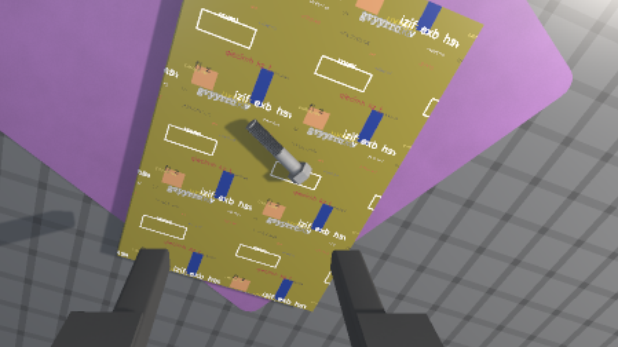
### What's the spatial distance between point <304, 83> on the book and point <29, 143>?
17.3 cm.

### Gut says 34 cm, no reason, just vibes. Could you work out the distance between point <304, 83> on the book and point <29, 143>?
17.3 cm.

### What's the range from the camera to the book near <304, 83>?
21 cm.

